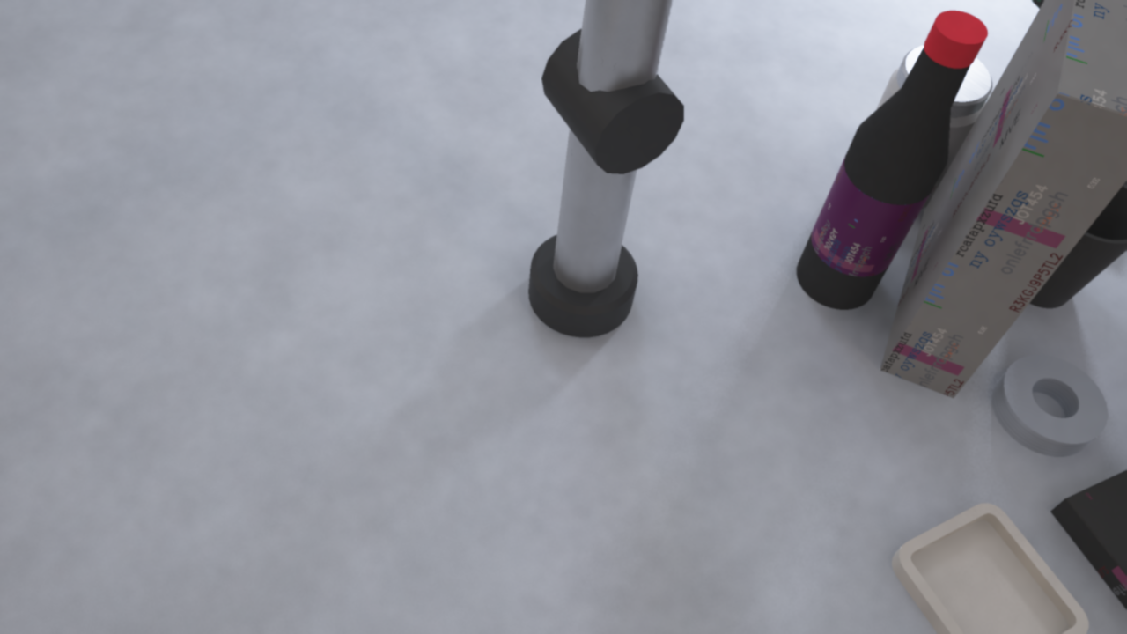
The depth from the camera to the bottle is 0.61 meters.
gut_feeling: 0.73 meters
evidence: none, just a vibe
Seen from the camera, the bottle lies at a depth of 0.61 meters.
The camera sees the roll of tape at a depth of 0.65 meters.
